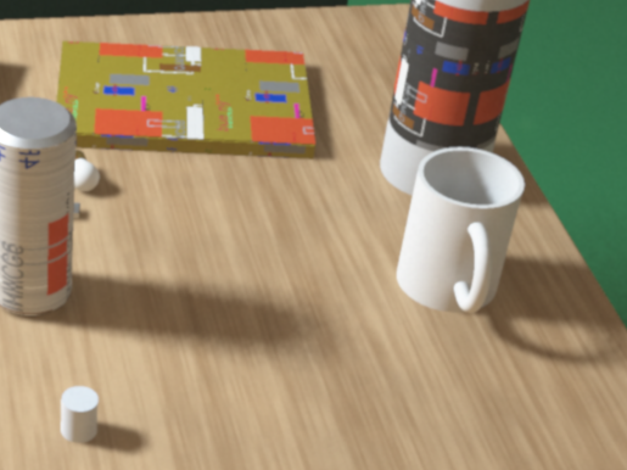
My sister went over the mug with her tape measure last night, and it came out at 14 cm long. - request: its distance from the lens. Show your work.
True size = 14.0 cm (as stated)
Opposite edges: (438, 310), (478, 150)
Size in the image = √((478 − 438)² + (310 − 150)²) = 165 px
Focal length ≈ 1520 px
Distance = focal length × true size / size in the image = 1520 × 14.0 / 165 = 129.0 cm
